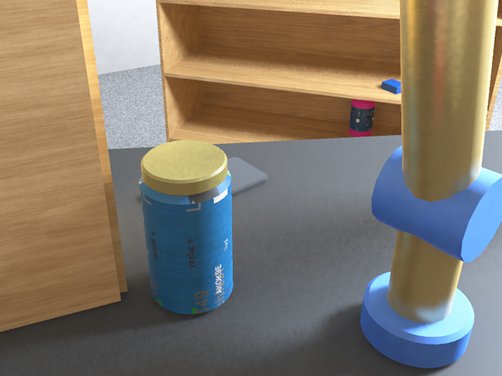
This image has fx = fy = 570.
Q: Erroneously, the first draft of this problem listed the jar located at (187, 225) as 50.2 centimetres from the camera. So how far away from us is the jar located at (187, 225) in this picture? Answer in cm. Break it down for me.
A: Physical span ≈ 7.5 cm
Edges: (144, 227), (231, 226)
Span in the image = √((231 − 144)² + (227 − 226)²) = 87 px
Depth = focal length × physical span / span in the image = 570 × 7.5 / 87 = 49.1 cm
